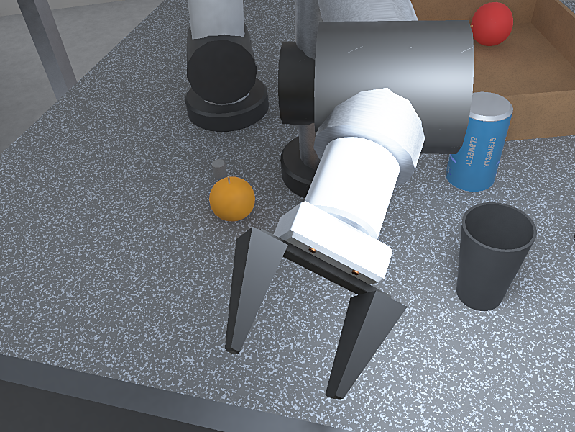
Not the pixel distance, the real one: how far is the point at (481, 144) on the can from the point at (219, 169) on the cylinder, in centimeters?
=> roughly 36 centimeters
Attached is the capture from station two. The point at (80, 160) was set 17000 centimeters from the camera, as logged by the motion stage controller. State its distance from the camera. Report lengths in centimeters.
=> About 84 centimeters, going by the photo. Is 17000 centimeters a typo?
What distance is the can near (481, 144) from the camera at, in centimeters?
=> Roughly 67 centimeters from the viewpoint.
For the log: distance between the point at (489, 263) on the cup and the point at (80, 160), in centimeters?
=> About 63 centimeters.
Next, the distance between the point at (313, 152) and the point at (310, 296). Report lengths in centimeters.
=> Straight line: 20 centimeters.
